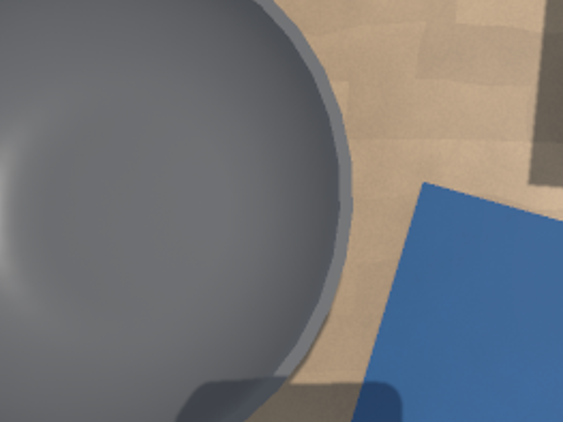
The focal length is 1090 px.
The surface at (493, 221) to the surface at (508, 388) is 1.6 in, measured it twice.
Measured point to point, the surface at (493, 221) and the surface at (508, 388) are 1.6 in apart.
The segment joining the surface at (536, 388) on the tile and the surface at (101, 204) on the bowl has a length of 4.8 in.
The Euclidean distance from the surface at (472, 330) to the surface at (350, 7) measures 3.5 in.
